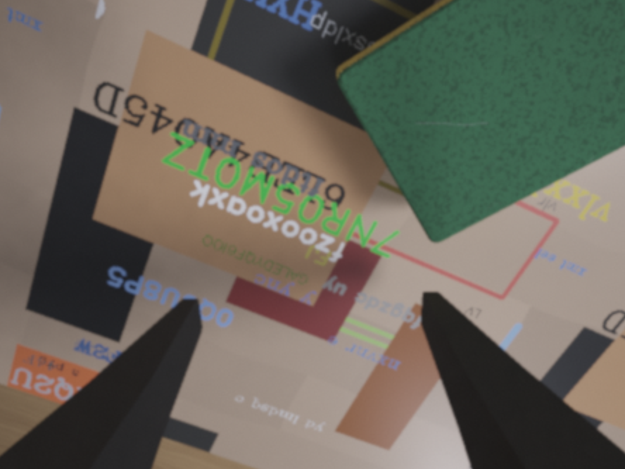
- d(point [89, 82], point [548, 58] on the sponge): 17.9cm
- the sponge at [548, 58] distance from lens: 13.1cm
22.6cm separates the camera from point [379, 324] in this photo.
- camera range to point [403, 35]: 13cm
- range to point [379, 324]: 22.6cm
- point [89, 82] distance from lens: 18cm
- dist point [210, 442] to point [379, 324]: 13cm
